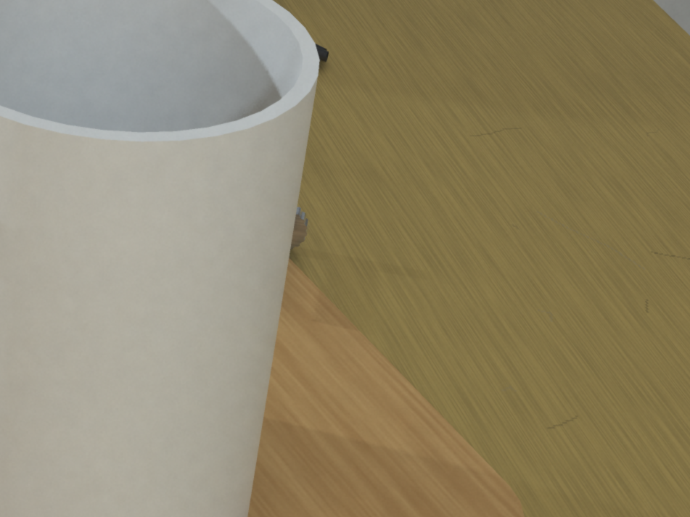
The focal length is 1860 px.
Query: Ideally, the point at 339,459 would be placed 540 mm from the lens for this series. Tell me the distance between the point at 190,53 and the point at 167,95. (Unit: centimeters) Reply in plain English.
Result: Looks like 1.1 cm.
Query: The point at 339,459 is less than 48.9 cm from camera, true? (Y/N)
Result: Y
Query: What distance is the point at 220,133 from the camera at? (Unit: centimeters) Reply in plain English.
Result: Roughly 30.4 cm from the viewpoint.
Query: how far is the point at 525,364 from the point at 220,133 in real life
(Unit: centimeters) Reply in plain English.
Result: roughly 15.9 cm
